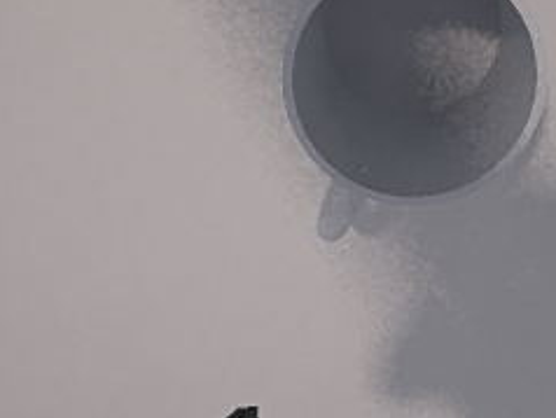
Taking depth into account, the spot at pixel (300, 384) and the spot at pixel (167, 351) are 7 centimetres apart.
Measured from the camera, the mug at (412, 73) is 28 centimetres away.
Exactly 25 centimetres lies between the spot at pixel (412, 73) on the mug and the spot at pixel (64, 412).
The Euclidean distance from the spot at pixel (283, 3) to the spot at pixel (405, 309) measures 14 centimetres.
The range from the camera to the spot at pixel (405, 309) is 31 centimetres.
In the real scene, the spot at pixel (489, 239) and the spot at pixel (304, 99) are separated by 12 centimetres, point to point.
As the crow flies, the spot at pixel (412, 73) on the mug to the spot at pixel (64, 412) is 25 centimetres.
